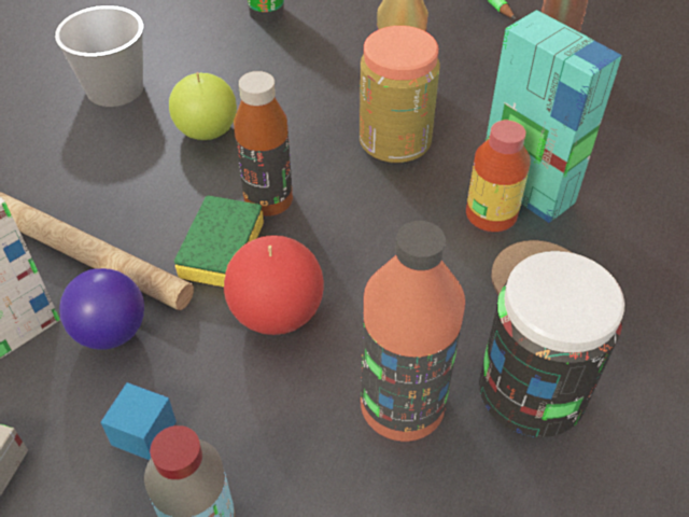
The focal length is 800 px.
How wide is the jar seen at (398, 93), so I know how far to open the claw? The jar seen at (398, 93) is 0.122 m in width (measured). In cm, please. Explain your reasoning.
Physical size ≈ 12.2 cm, as given
So the width is 12.2 cm.
